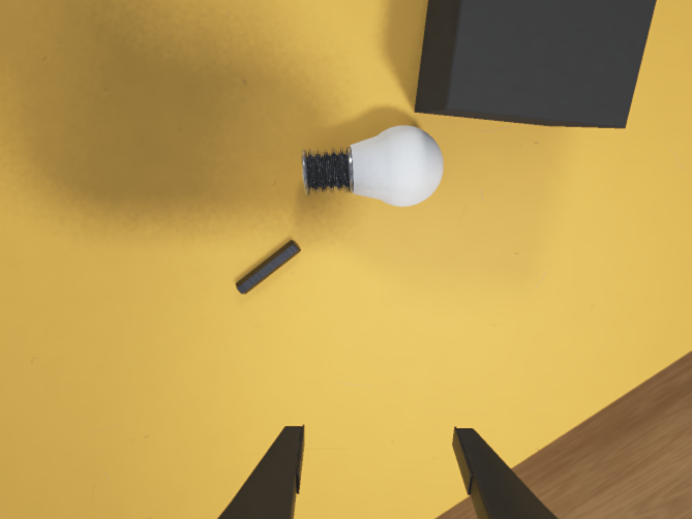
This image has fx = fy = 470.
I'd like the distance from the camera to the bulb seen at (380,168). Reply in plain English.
23.5 centimetres, roughly.

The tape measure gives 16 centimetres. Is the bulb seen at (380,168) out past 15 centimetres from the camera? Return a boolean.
True

